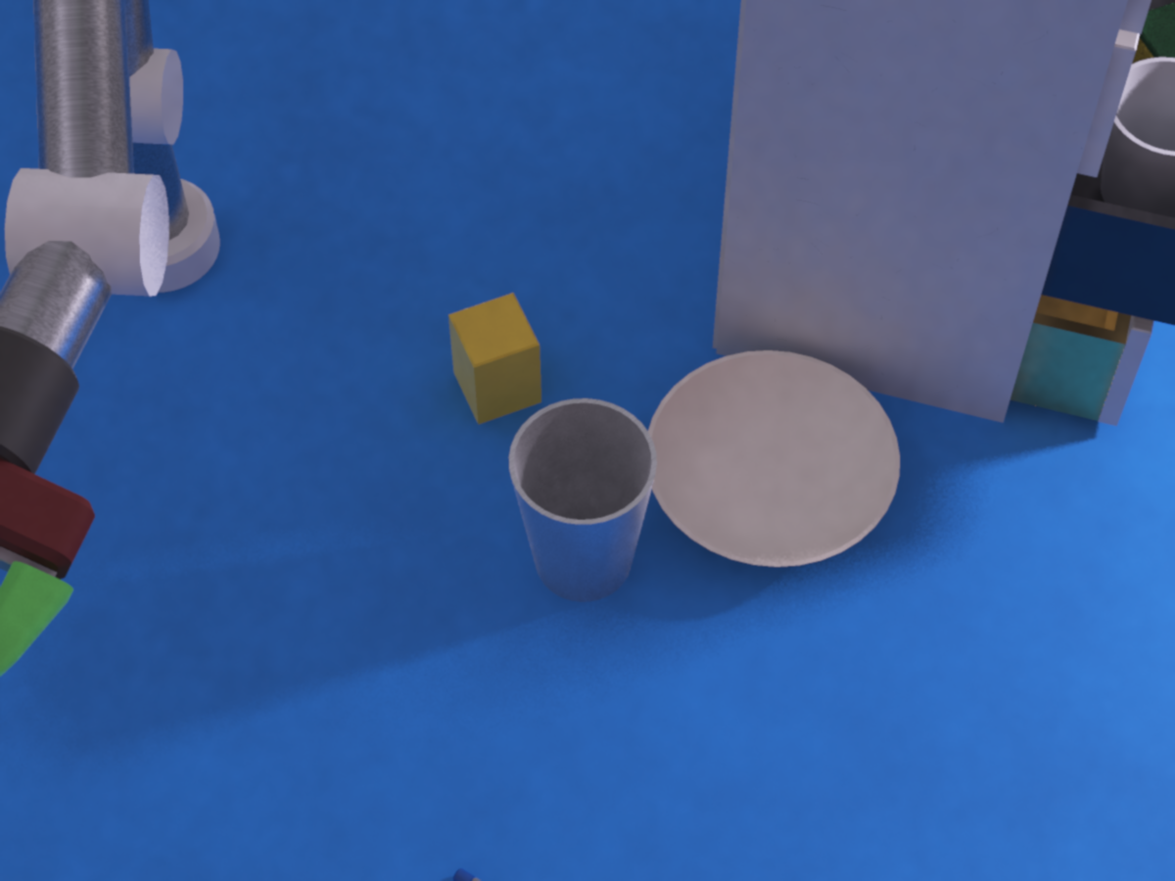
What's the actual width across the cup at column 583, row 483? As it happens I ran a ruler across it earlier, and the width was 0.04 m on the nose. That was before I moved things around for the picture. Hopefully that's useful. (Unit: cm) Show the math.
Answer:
Real size ≈ 4.0 cm (from the question)
No estimate is needed, so the answer is 4.0 cm.
